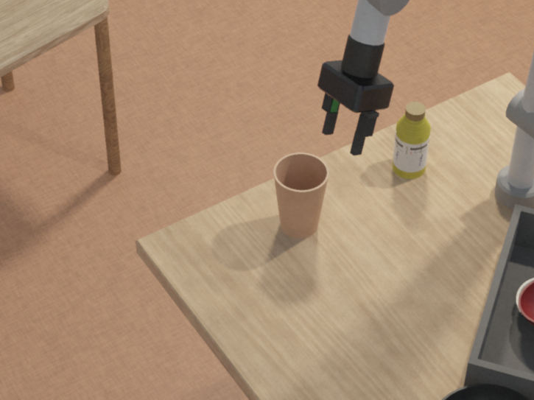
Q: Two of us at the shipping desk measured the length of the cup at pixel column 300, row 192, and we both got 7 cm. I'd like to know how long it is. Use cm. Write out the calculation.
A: Real size ≈ 7.0 cm, as given
So the length is 7.0 cm.
